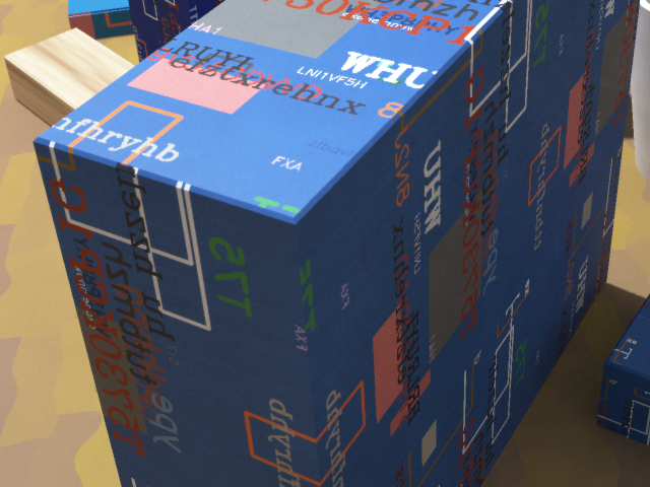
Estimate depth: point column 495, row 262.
Depth: 29.7 centimeters.
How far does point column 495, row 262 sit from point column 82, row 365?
I'd say 16.8 centimeters.
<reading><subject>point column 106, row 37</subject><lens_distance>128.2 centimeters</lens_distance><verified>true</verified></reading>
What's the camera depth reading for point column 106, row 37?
The camera is 128.2 centimeters from point column 106, row 37.
